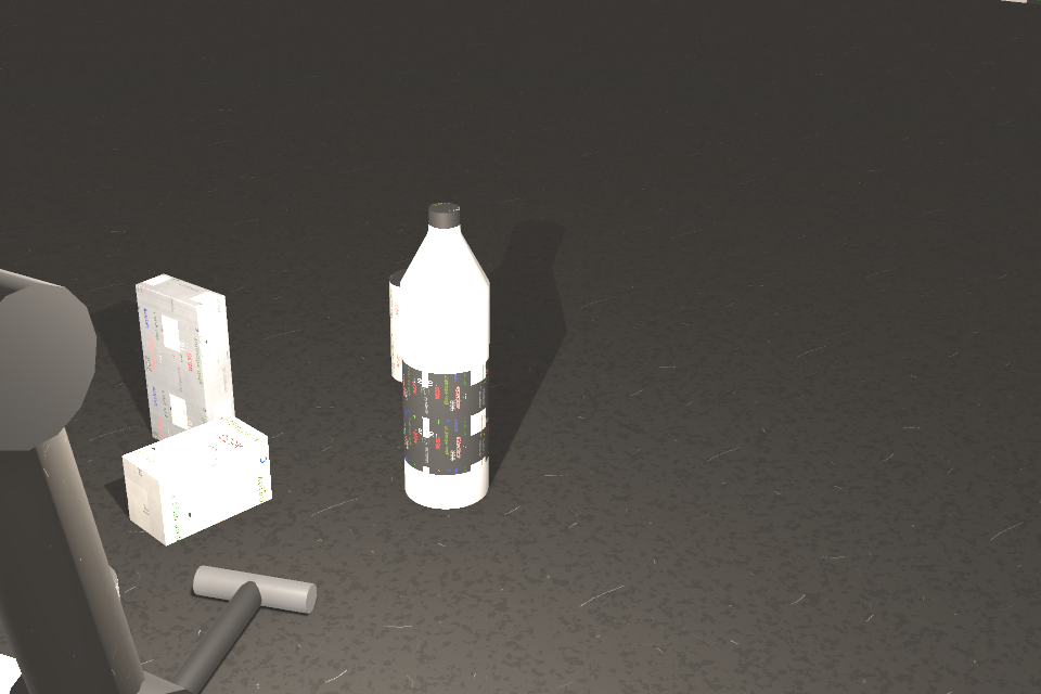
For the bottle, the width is 8cm.
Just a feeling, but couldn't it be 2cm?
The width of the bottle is 8cm.
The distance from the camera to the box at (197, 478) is 135cm.
